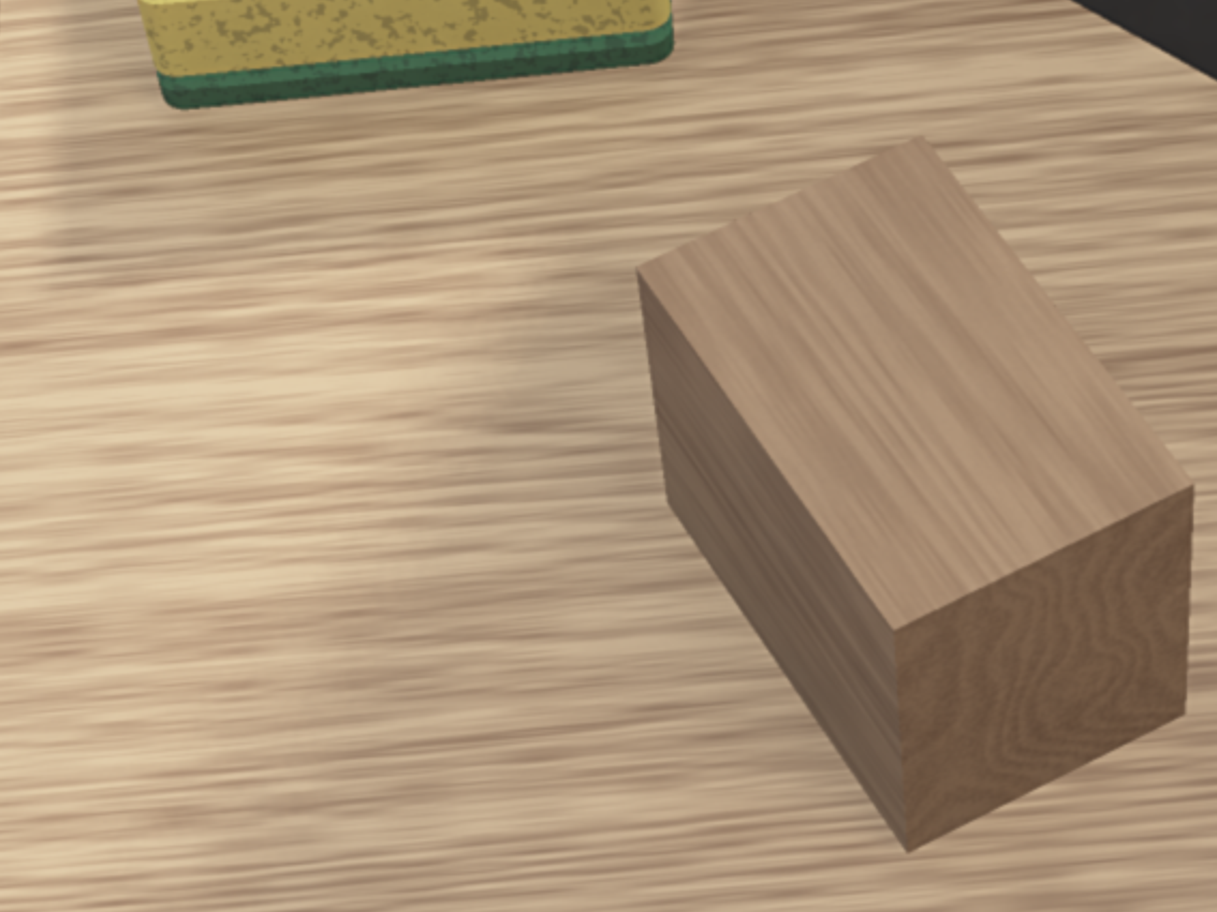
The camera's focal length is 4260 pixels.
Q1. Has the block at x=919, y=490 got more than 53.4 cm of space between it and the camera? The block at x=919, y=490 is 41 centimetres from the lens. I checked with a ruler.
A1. no

